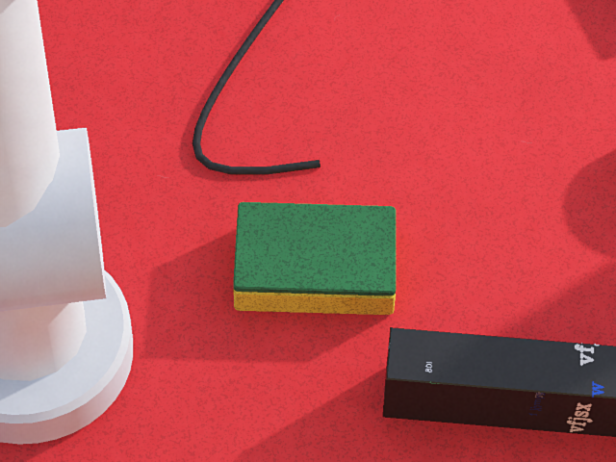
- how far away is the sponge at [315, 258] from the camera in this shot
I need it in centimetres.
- Around 119.3 cm.
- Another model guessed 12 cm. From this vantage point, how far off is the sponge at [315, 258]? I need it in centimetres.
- Roughly 119.3 cm.
